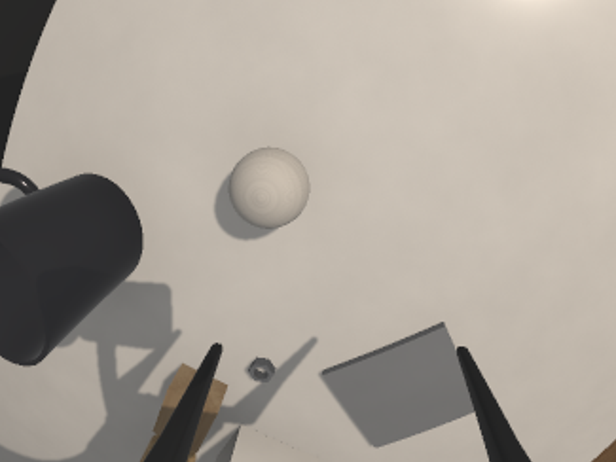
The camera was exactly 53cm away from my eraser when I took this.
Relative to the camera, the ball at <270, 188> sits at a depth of 18.7cm.
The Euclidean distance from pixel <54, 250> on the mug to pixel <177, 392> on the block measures 13.9cm.
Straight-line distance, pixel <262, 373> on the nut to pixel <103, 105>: 21.2cm.
